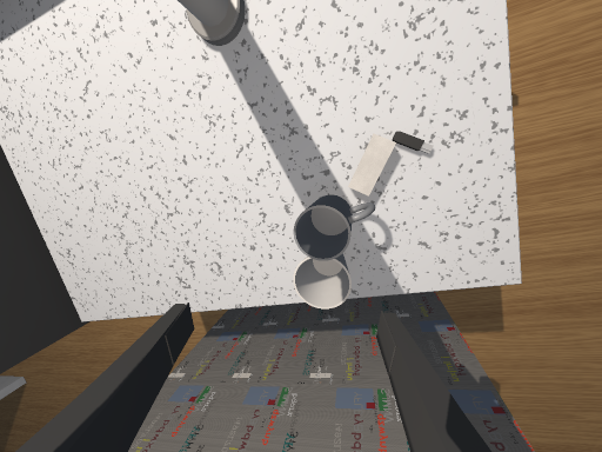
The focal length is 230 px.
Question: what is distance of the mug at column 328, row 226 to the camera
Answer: 40.5 cm

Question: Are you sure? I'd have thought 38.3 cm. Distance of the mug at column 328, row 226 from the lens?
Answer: 40.5 cm

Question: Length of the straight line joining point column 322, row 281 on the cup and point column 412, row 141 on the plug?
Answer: 26.2 cm

